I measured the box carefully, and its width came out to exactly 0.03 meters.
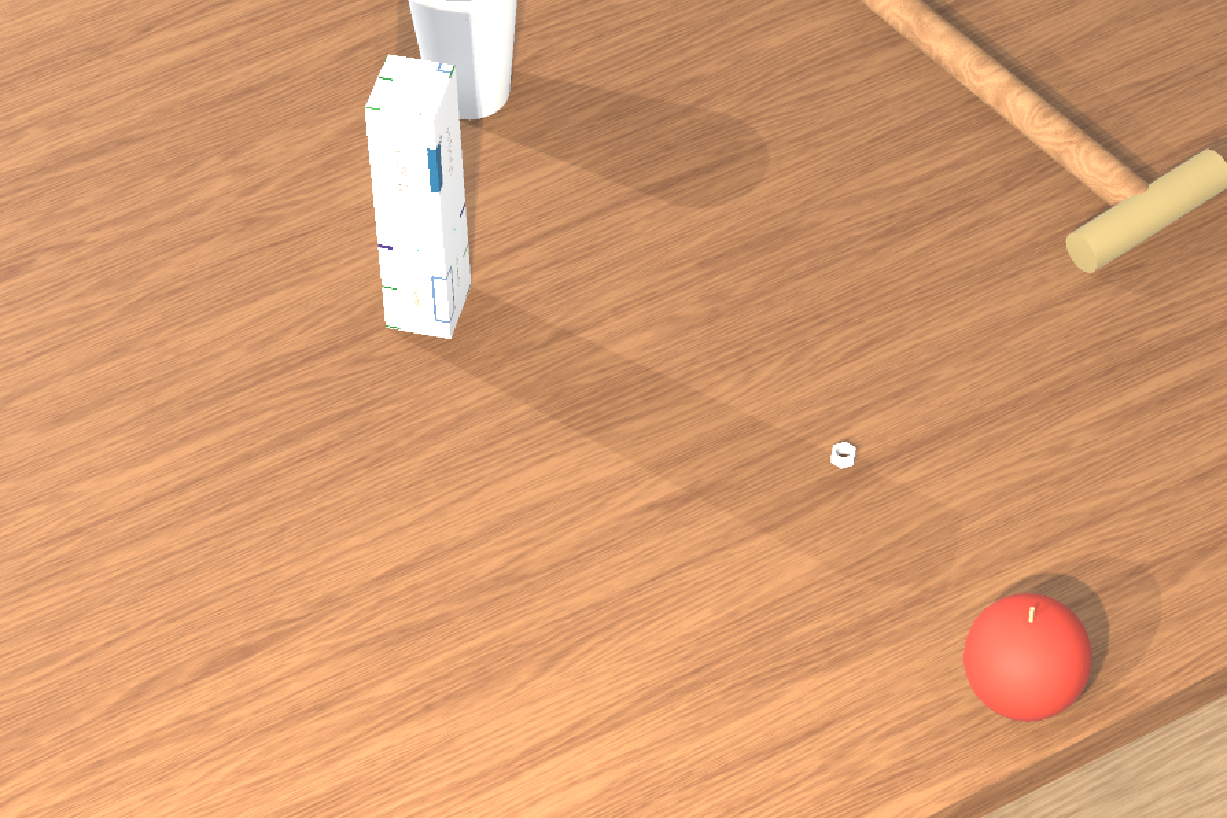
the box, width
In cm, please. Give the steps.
Physical size = 3.0 cm (given)
Answer: 3.0 cm
